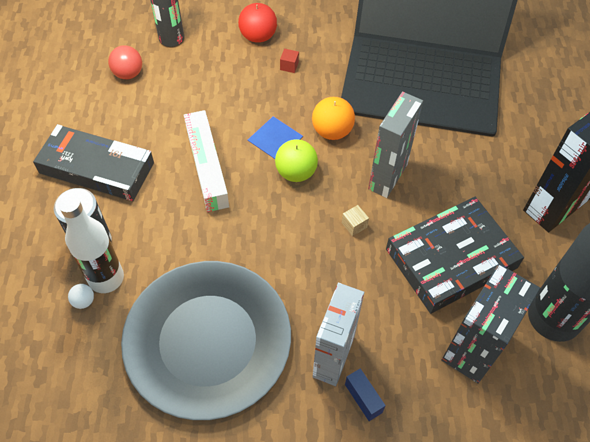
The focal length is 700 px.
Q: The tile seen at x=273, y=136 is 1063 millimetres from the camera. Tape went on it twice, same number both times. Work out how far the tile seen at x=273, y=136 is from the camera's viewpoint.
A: 1063 millimetres
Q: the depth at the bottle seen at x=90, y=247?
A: 830 millimetres
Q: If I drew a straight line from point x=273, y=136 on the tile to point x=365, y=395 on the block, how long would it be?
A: 425 millimetres
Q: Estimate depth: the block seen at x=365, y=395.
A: 828 millimetres
